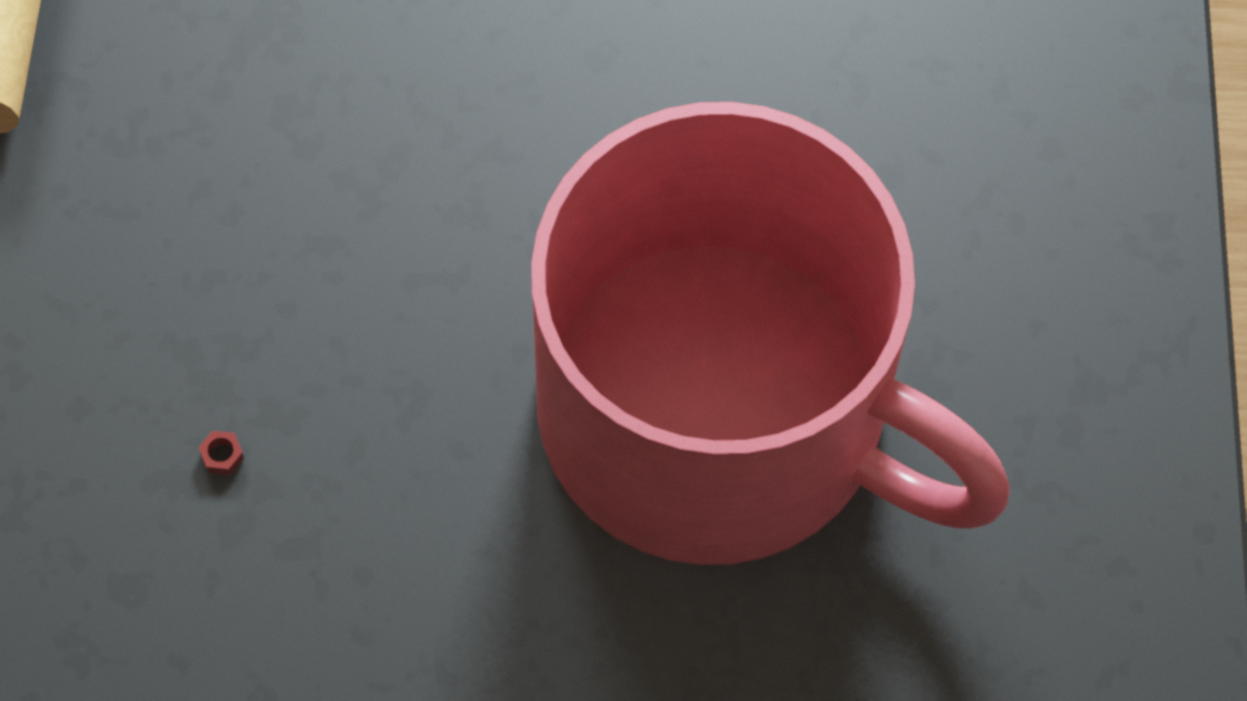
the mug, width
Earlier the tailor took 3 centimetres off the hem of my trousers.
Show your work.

Distance ≈ 71.2 cm
Endpoints: (535, 359), (911, 304)
Apparent size = √((911 - 535)² + (359 - 304)²) = 380 px
Focal length ≈ 3080 px
Real size = distance × apparent size / focal length = 71.2 × 380 / 3080 = 8.8 cm
